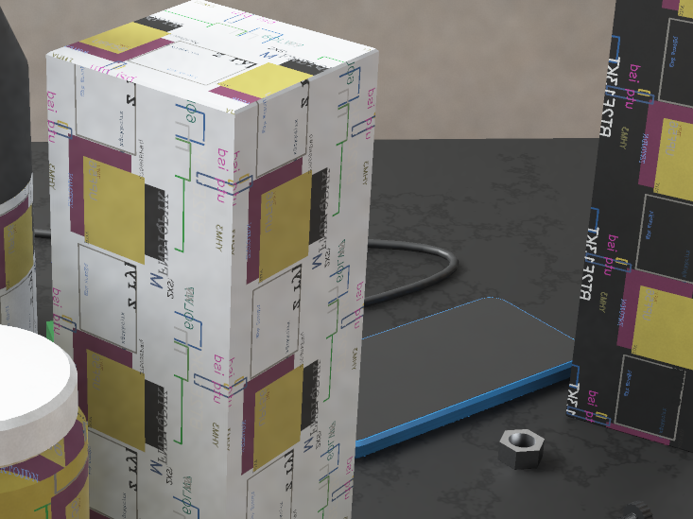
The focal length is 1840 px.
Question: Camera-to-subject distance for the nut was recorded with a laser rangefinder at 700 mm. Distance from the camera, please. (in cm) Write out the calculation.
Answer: Distance from the camera = 70.0 cm (your figure)
So the depth is 70.0 cm.
